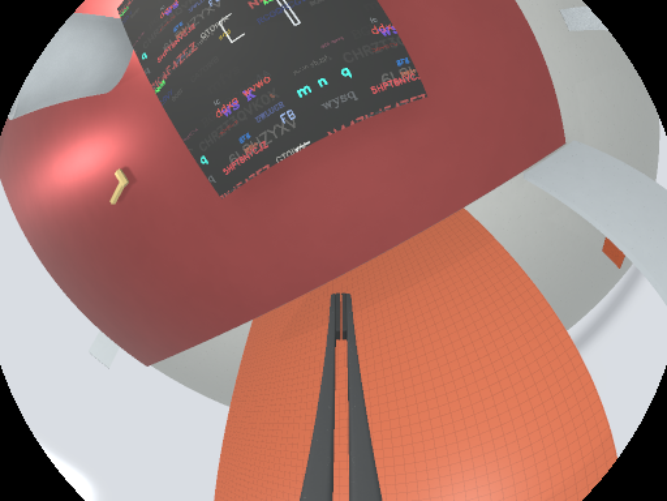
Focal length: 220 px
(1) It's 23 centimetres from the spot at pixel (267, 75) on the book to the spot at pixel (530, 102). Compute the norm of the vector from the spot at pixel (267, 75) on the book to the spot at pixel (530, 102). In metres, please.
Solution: 0.23 meters
